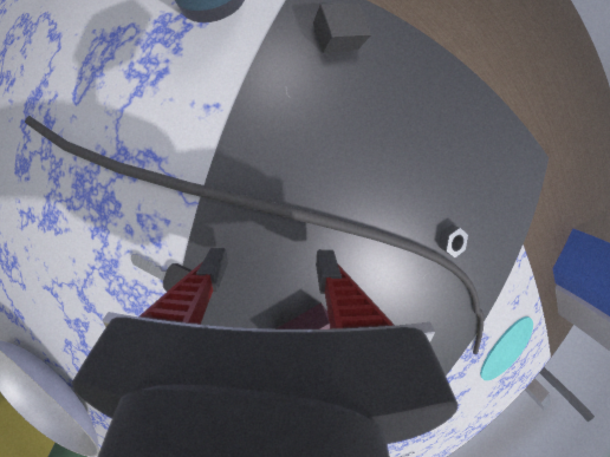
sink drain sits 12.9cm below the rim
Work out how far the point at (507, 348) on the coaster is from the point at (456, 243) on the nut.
21.7cm

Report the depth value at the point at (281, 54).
12cm

